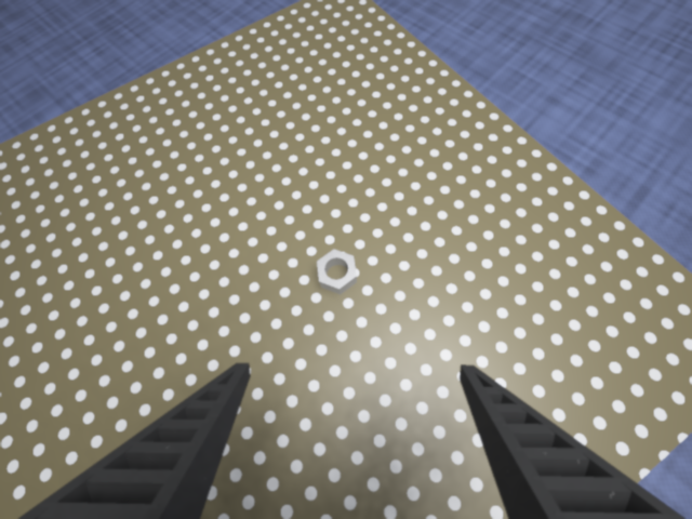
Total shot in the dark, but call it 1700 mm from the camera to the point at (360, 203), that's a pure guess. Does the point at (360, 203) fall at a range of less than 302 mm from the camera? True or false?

True

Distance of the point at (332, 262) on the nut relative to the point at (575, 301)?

126 mm

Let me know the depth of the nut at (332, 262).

193 mm

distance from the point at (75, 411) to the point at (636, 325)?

277 mm

